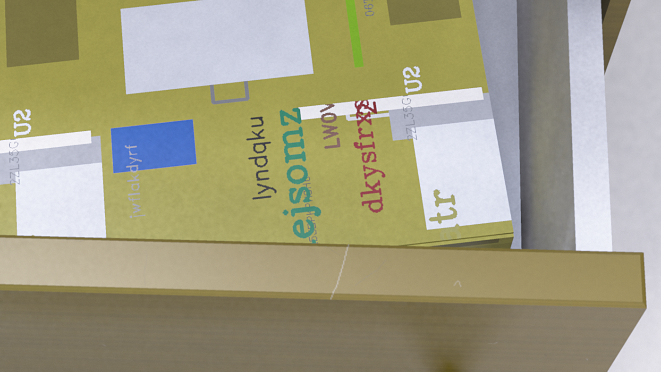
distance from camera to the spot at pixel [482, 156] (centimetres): 42
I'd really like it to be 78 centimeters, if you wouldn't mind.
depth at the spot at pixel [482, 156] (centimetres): 42
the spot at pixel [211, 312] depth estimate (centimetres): 29
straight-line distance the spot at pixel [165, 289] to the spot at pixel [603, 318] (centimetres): 9
